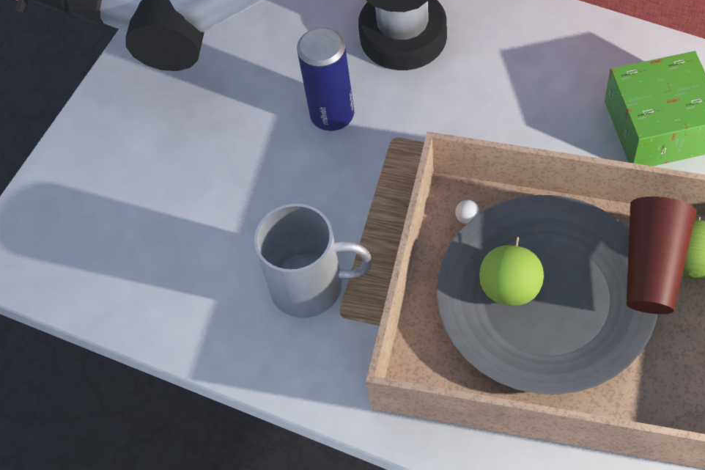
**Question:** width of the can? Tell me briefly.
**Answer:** The can: about 5 cm.

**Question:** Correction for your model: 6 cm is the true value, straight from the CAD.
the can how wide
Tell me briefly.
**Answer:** 6 cm wide.

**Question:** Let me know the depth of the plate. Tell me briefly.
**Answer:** 143 cm.

